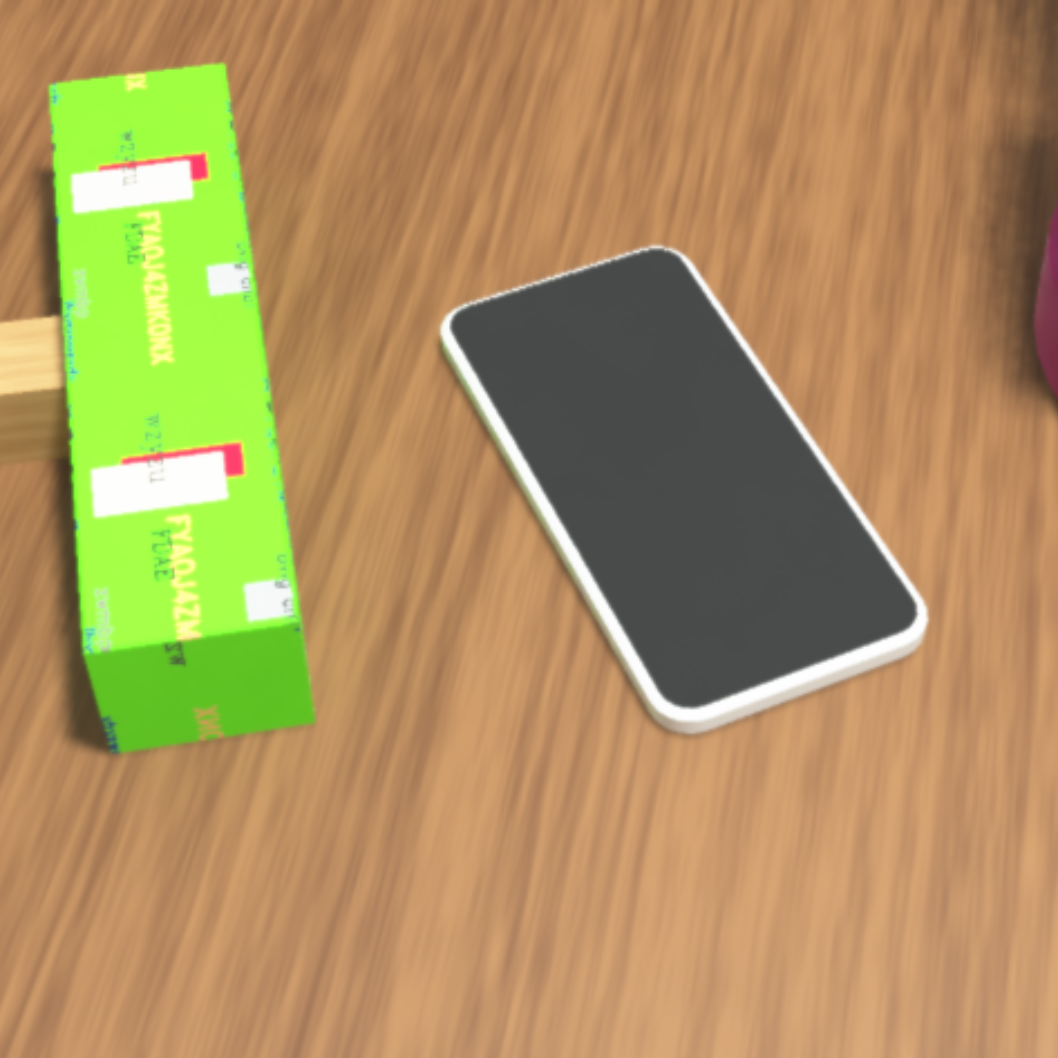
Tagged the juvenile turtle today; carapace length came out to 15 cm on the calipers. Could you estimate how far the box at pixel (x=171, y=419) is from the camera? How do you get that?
Actual size ≈ 4.7 cm
Endpoints: (70, 420), (269, 393)
Size in the image = sqrt((269 - 70)^2 + (420 - 393)^2) = 201 px
Focal length ≈ 2410 px
Distance from the camera = focal length * actual size / size in the image = 2410 * 4.7 / 201 = 56.4 cm
